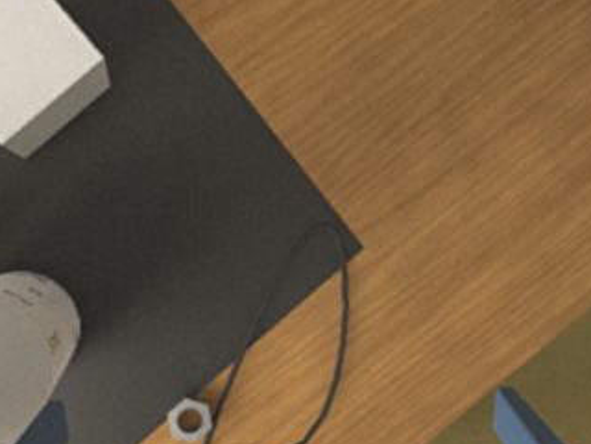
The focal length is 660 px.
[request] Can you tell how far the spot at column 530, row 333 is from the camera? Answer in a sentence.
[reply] The camera sees the spot at column 530, row 333 at a depth of 470 millimetres.
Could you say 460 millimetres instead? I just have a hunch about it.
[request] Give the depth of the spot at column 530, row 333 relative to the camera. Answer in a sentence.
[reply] In camera coordinates, the spot at column 530, row 333 has a depth of 470 millimetres.
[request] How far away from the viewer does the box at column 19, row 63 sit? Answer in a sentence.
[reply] The camera sees the box at column 19, row 63 at a depth of 330 millimetres.
